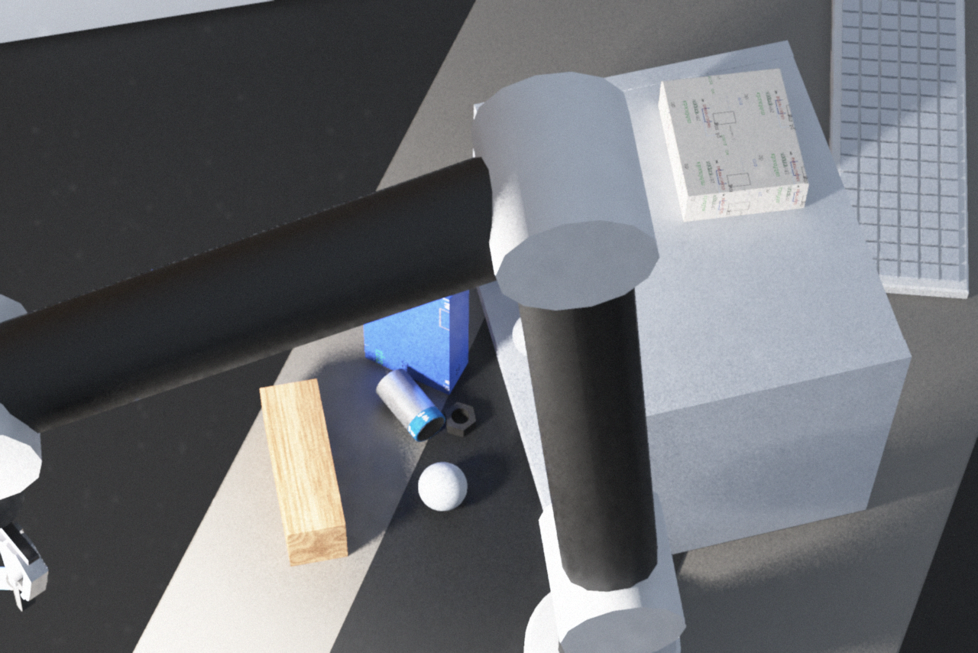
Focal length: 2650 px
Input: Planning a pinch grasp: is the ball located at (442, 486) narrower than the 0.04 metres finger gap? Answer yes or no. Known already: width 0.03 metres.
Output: Yes.
